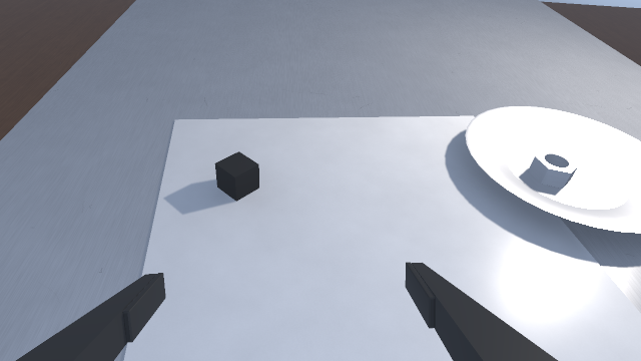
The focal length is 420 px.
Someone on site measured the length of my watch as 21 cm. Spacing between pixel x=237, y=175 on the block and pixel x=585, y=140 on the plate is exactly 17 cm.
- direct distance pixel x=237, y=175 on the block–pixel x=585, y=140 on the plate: 17 cm
